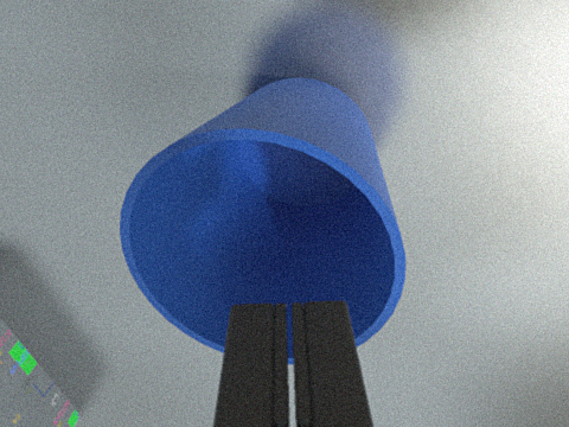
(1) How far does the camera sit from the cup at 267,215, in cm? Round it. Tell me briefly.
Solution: It's 22 centimeters away.
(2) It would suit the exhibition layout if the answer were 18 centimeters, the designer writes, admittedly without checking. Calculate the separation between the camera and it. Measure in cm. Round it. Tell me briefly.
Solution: Maybe 22 centimeters.
